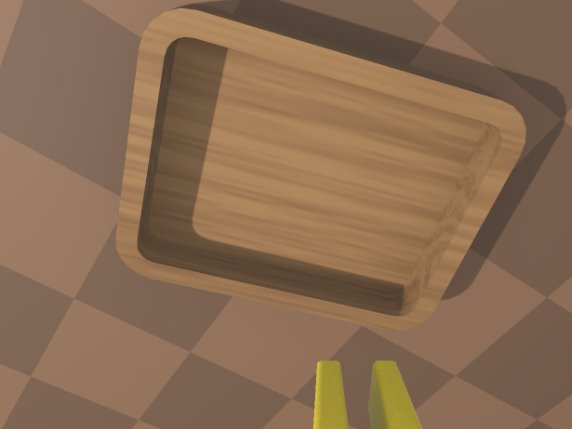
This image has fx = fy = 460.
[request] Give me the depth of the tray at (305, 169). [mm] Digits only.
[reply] 163
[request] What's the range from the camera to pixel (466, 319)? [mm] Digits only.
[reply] 200
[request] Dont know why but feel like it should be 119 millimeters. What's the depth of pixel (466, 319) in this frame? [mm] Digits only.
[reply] 200
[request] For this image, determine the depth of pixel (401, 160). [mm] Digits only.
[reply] 162
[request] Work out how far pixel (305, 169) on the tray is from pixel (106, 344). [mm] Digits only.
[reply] 123
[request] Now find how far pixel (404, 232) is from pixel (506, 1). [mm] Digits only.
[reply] 83
